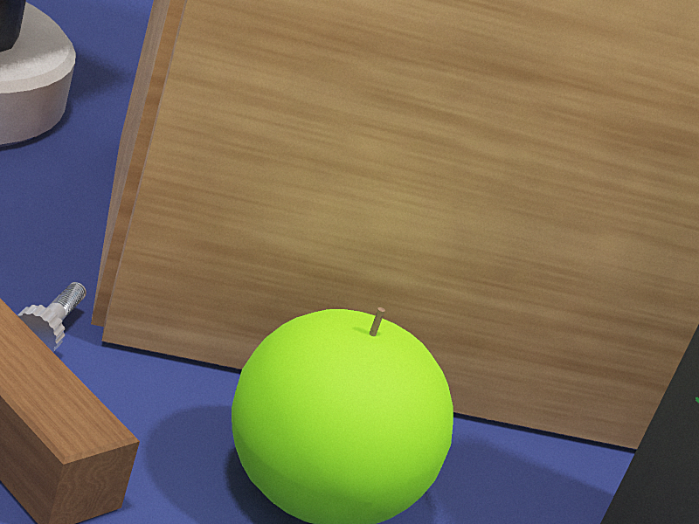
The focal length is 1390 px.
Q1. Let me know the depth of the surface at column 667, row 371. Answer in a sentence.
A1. Seen from the camera, the surface at column 667, row 371 lies at a depth of 566 mm.

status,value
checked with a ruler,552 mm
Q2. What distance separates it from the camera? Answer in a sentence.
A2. The range from the camera to the surface at column 667, row 371 is 552 mm.

